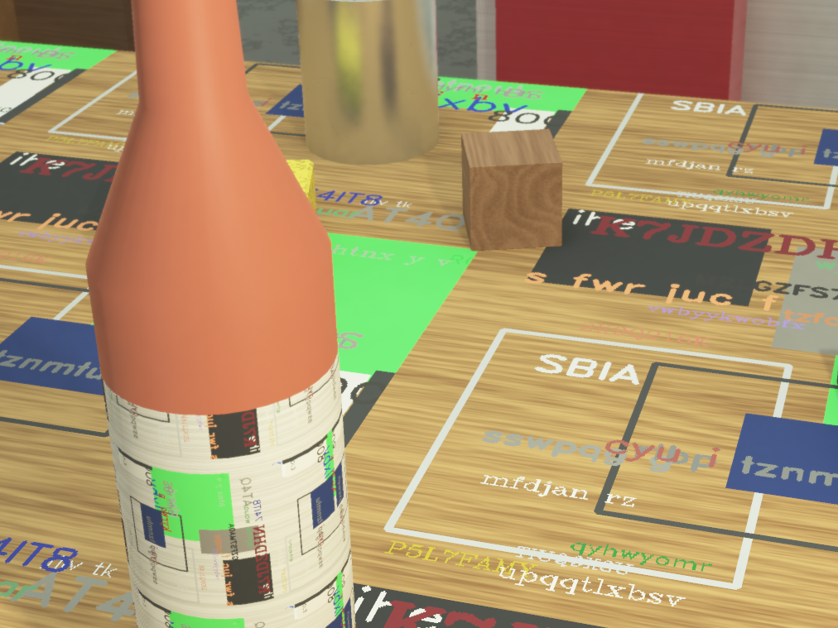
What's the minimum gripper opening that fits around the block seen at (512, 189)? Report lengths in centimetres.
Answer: 5.8 cm
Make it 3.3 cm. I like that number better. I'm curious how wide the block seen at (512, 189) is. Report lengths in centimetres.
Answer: 5.8 cm
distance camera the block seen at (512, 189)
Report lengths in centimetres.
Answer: 90.2 cm
